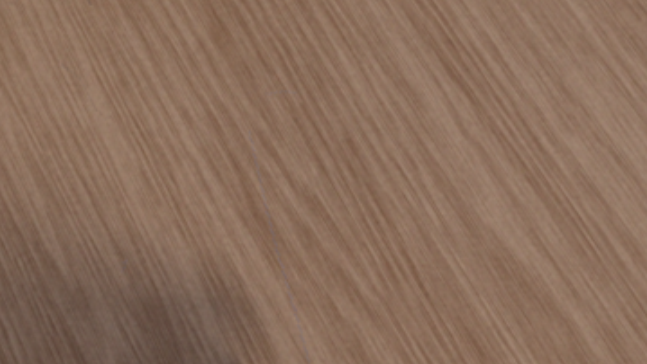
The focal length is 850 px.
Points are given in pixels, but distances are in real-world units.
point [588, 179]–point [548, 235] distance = 0.6 inches
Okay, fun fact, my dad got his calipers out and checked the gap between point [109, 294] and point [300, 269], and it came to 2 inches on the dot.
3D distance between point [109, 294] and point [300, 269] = 2 inches
